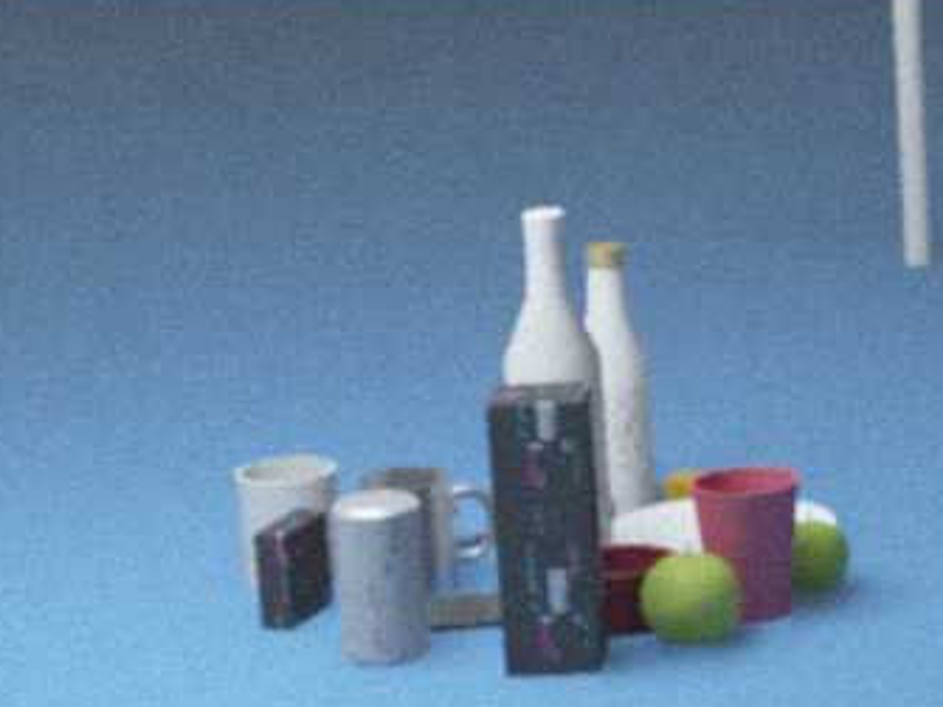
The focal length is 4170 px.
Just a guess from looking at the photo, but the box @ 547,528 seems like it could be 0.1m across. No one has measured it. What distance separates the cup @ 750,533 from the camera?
3.16m.
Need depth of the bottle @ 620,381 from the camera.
3.47m.
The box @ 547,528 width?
0.07m.
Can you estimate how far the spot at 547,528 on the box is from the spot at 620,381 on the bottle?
0.42m.
